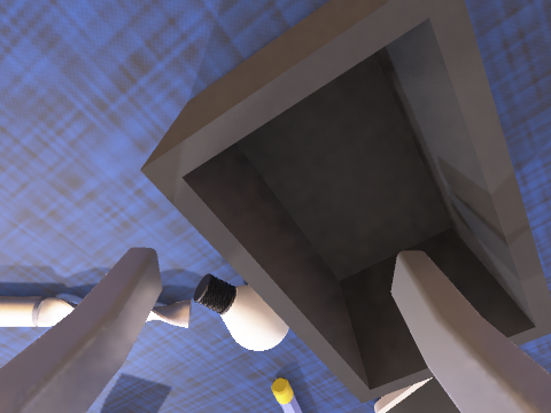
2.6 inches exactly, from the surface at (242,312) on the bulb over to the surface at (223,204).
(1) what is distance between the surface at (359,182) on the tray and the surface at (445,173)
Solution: 1.2 inches
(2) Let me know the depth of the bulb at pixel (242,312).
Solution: 5.1 inches
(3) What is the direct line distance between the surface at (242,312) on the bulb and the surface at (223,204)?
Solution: 2.6 inches
